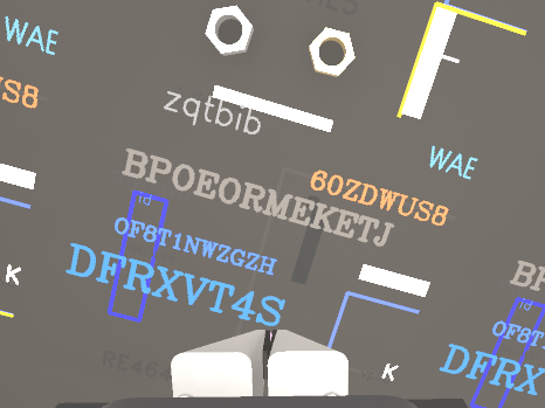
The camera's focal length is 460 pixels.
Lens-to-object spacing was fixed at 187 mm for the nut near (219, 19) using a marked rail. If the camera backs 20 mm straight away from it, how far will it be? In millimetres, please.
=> That comes to 207 mm.
